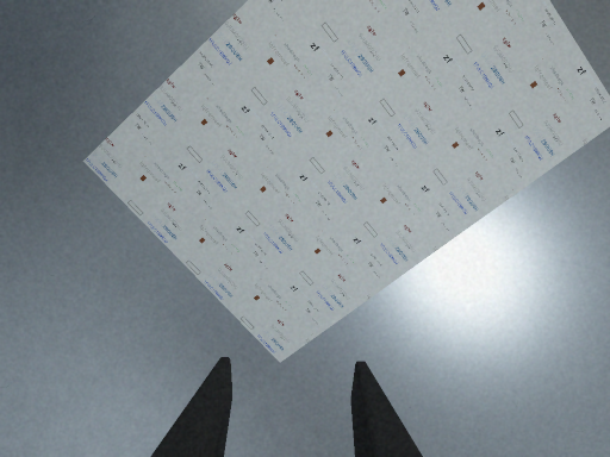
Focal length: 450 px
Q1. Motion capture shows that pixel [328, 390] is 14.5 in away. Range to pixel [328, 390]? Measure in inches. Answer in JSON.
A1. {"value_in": 14.5}

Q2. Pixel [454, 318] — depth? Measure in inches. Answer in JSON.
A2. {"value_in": 13.5}

